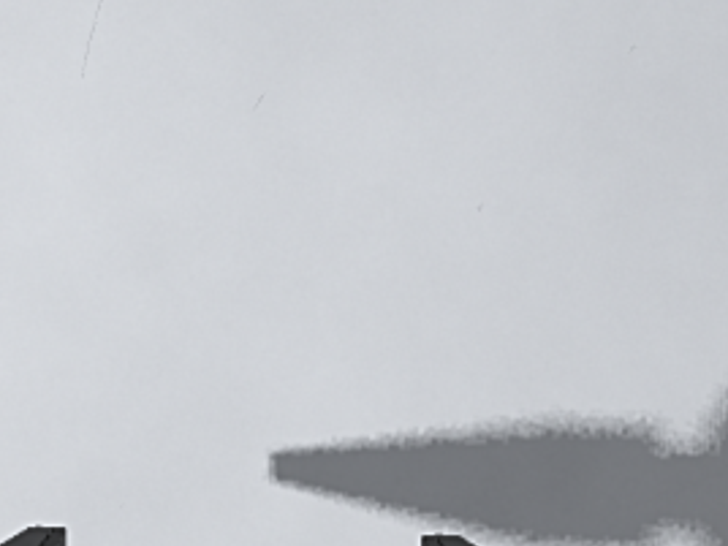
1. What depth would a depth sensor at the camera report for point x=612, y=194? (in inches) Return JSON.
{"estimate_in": 9}
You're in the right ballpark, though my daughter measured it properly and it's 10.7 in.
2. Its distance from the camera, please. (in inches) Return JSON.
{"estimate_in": 10.7}
